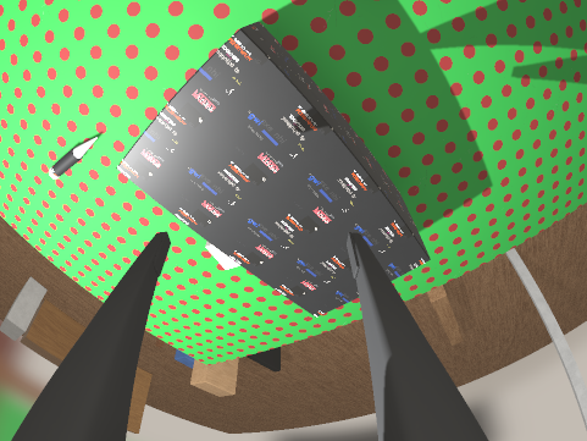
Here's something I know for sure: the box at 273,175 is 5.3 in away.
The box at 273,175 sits 5.3 in from the camera.
